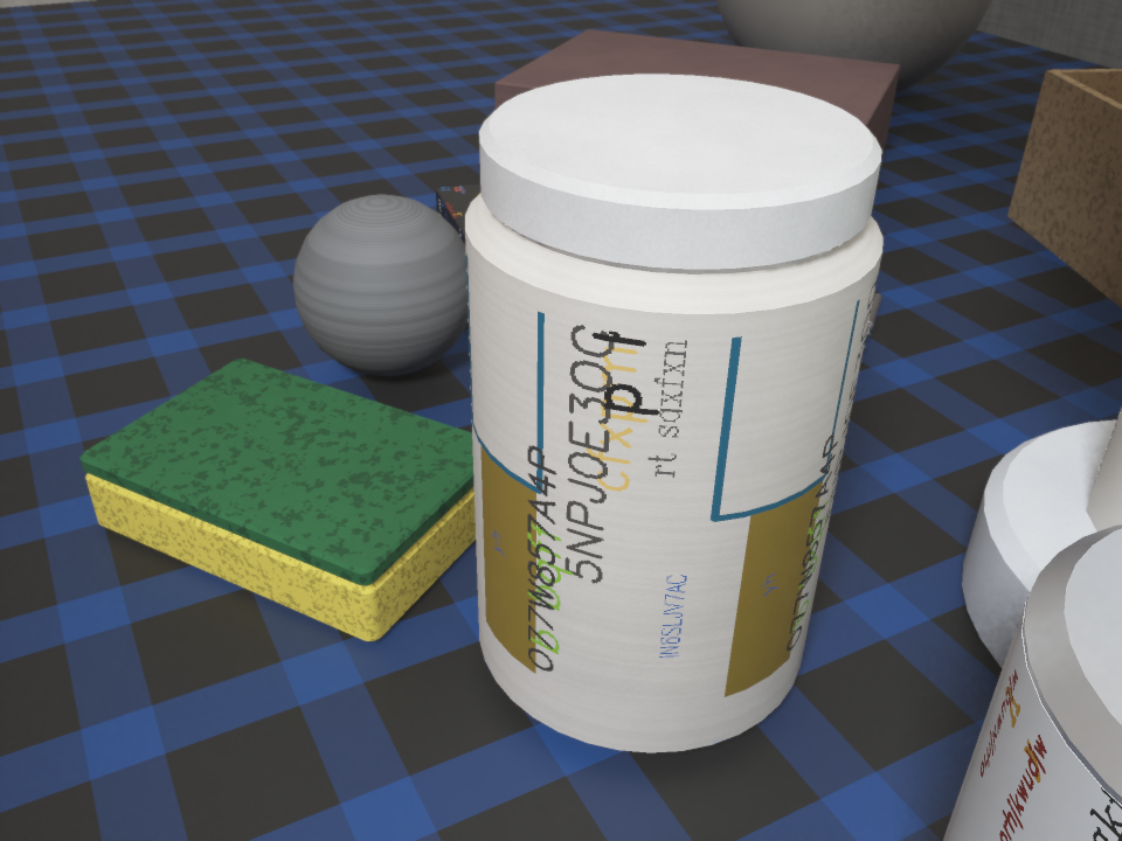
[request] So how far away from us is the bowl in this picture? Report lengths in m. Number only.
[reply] 0.65
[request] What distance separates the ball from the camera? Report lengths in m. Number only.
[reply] 0.359
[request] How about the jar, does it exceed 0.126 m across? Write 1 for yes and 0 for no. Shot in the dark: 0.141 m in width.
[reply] 0
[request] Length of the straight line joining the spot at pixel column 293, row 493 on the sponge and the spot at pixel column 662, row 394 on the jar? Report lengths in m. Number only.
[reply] 0.14
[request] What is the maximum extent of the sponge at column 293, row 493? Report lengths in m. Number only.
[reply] 0.109
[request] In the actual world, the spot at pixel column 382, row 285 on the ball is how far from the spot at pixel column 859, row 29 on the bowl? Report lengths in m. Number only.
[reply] 0.428
